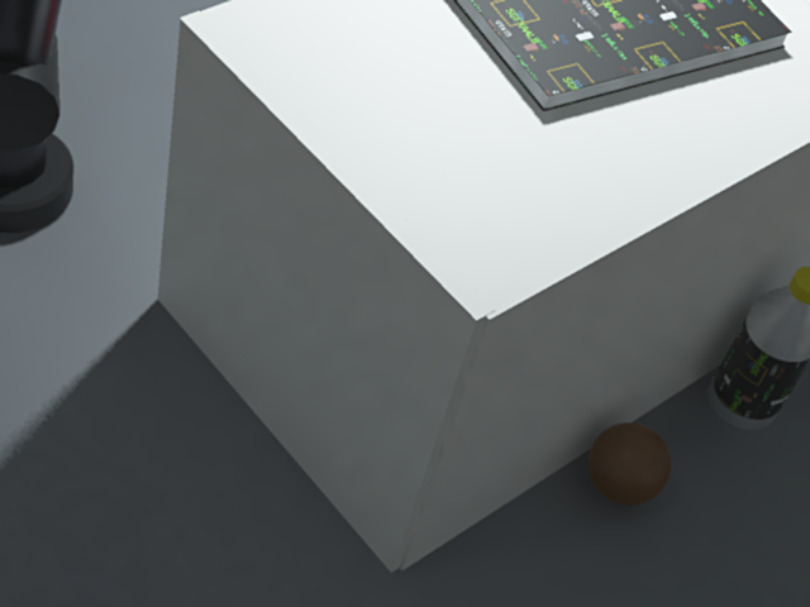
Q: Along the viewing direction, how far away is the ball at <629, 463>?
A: 116.8 cm
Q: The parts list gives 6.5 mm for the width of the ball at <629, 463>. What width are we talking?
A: Roughly 6.5 cm. The 6.5 mm figure must have the wrong number or unit.
